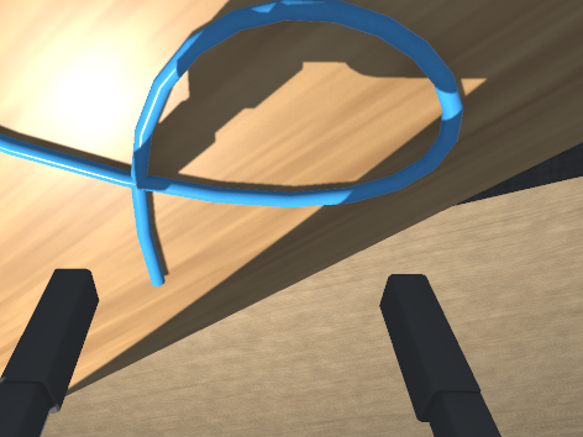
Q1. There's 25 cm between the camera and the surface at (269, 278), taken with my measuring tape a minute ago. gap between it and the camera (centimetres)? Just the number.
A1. 25

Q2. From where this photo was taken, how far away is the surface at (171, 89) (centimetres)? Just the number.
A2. 17.2

